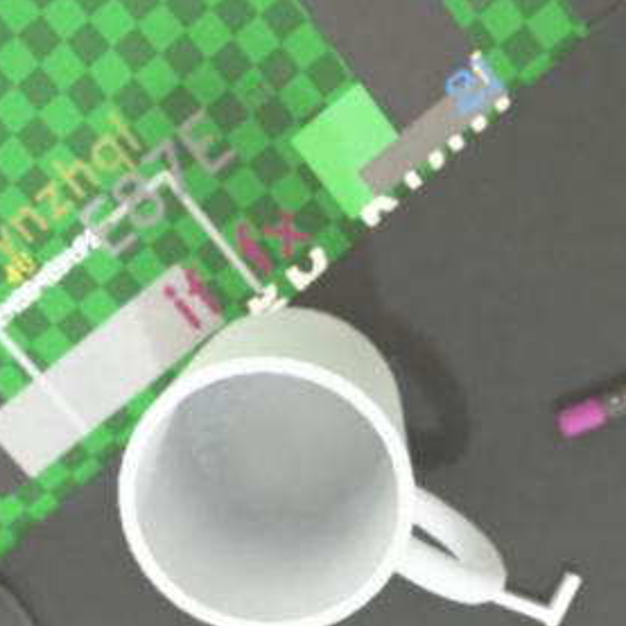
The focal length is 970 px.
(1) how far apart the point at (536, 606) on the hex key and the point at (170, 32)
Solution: 21.2 centimetres.
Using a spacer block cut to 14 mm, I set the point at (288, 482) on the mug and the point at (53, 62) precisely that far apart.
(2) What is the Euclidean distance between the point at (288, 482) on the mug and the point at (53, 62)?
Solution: 14 mm can't be right. It looks like about 14.4 centimetres.
